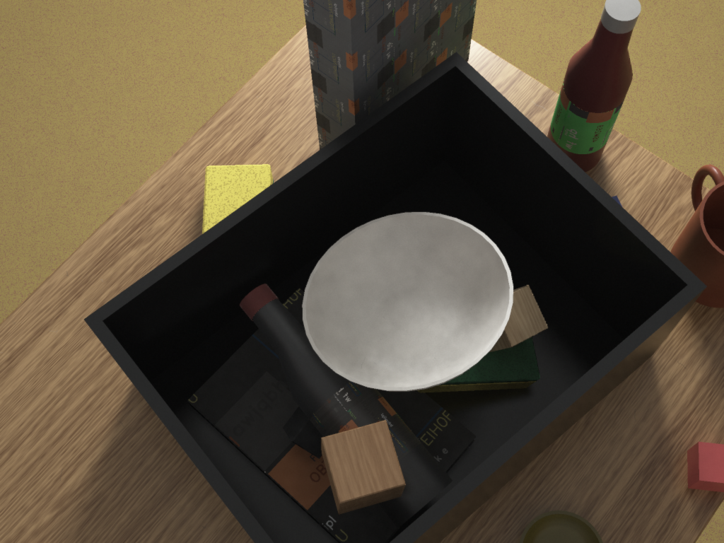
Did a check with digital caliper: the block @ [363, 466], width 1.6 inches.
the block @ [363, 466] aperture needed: 1.6 inches
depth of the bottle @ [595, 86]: 26.3 inches
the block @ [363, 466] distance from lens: 21.7 inches
